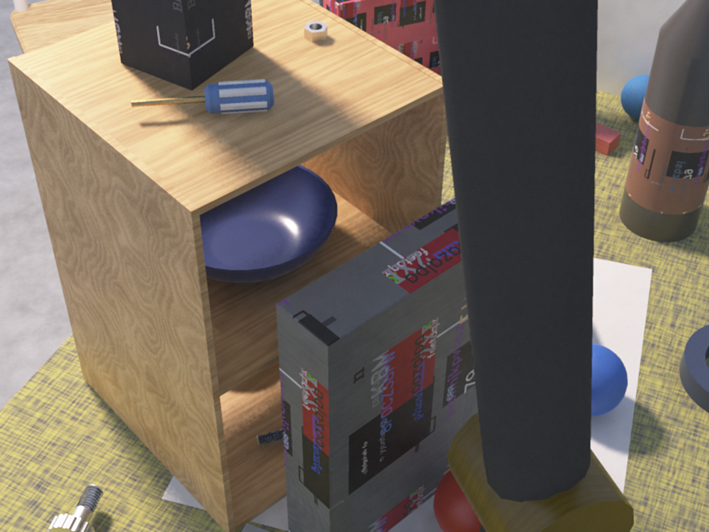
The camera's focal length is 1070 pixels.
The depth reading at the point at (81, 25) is 2.24 m.
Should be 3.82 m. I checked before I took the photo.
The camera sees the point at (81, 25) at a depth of 3.82 m.
